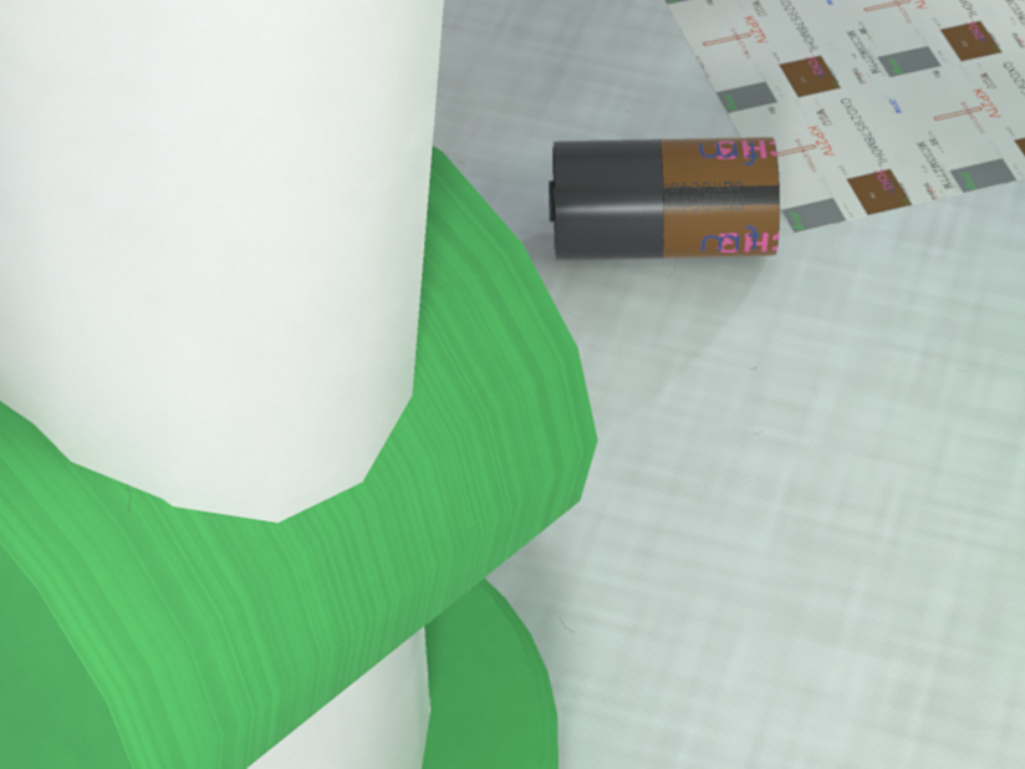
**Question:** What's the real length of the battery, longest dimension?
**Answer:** 6.2 cm

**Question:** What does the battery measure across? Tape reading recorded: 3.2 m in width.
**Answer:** That 3.2 m doesn't fit this picture. I'd estimate 3.2 cm.

